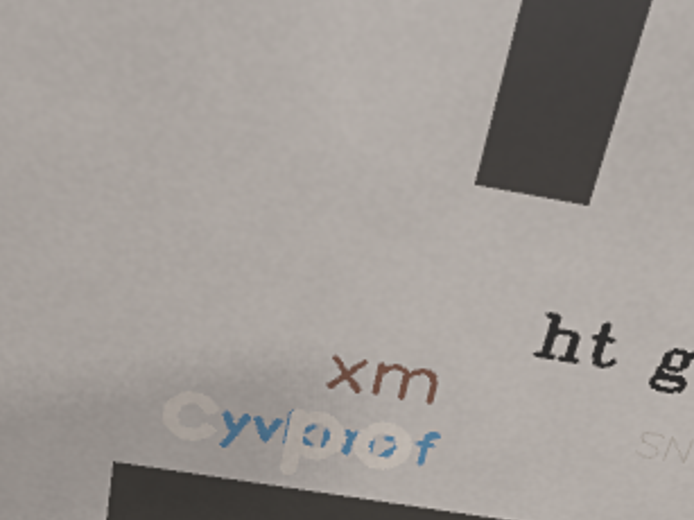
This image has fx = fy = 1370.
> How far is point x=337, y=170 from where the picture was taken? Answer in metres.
0.11 m.
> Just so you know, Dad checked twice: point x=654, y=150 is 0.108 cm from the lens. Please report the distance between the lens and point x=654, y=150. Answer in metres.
Roughly 0.108 m. The 0.108 cm figure must have the wrong number or unit.
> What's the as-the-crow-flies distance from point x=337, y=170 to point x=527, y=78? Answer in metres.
0.017 m.
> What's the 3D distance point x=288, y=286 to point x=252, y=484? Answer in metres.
0.023 m.
